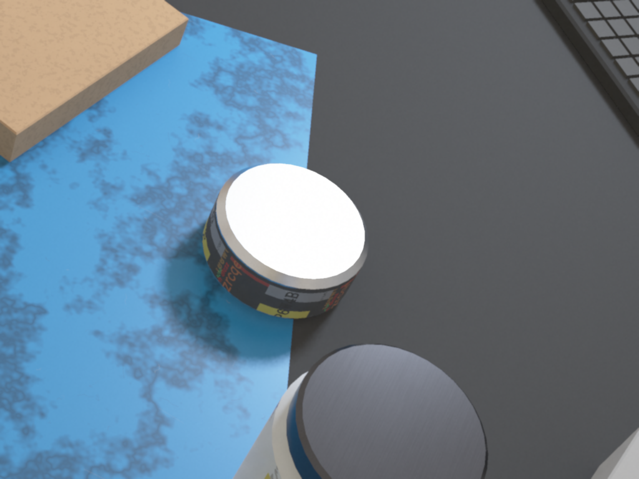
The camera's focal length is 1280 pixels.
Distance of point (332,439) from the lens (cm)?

About 46.9 centimetres.

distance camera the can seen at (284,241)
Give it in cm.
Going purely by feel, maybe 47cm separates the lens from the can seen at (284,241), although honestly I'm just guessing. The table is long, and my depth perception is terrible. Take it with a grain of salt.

About 66 centimetres.

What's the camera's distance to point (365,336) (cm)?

About 68.6 centimetres.

